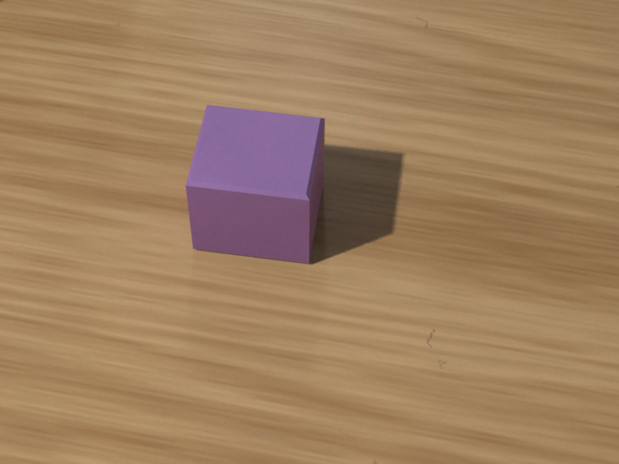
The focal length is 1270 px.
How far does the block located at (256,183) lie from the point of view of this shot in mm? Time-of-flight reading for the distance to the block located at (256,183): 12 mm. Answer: 12 mm can't be right. It looks like about 359 mm.
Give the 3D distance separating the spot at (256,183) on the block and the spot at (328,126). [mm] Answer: 64 mm
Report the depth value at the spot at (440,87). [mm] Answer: 426 mm
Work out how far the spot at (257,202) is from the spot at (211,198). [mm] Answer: 13 mm
